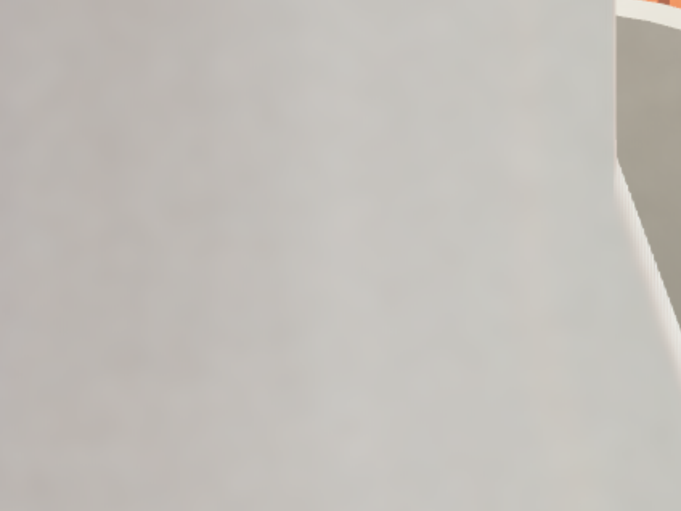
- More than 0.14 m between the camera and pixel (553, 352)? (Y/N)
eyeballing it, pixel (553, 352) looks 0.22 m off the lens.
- Y
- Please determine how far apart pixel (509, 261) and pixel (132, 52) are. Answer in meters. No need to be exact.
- About 0.02 m.
